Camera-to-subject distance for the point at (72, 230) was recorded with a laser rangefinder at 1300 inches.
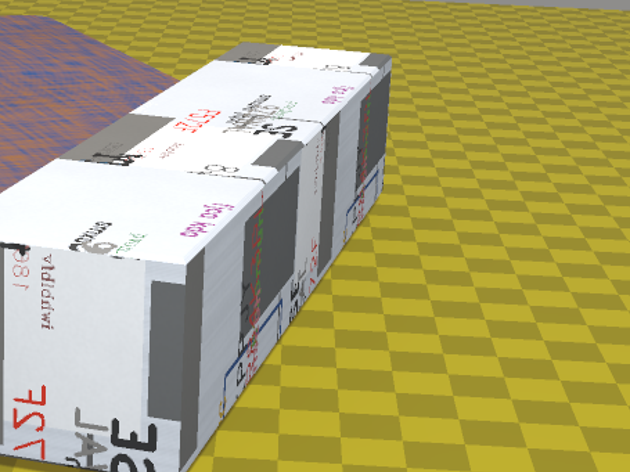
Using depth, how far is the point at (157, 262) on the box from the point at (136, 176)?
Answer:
Around 1.8 inches.
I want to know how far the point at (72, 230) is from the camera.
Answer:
About 9.8 inches, going by the photo. Is 1300 inches a typo?
